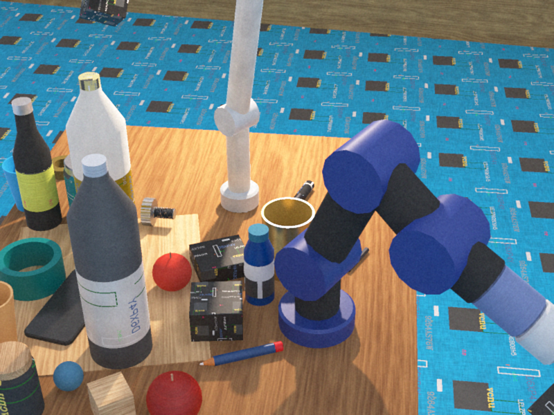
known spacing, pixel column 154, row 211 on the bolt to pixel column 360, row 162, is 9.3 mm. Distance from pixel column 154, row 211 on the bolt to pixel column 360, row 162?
That 9.3 mm doesn't fit this picture. I'd estimate 543 mm.

